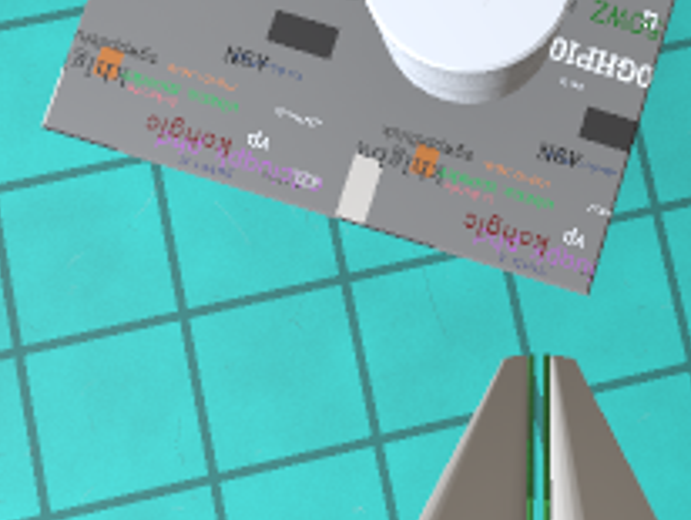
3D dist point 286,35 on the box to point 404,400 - 9.4 cm.
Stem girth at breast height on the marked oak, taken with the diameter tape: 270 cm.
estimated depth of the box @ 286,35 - 17.3 cm.
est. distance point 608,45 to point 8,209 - 15.2 cm.
